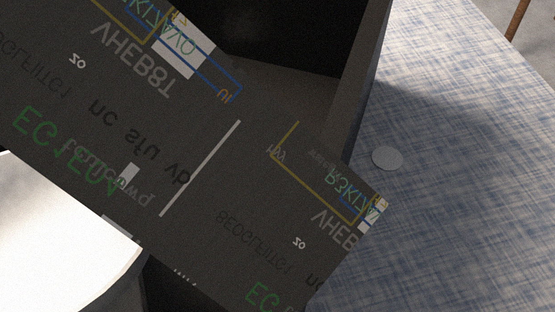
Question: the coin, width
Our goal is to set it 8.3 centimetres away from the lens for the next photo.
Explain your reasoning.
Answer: Depth ≈ 43.7 cm
Endpoints: (372, 153), (402, 163)
Size in the image = sqrt((402 - 372)^2 + (163 - 153)^2) = 32 px
Focal length ≈ 540 px
Real size = depth * size in the image / focal length = 43.7 * 32 / 540 = 2.6 cm
